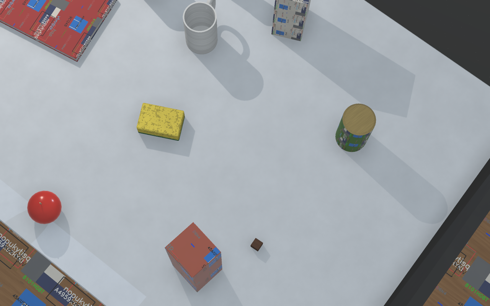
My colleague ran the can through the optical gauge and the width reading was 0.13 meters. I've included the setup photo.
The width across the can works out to 0.13 meters.
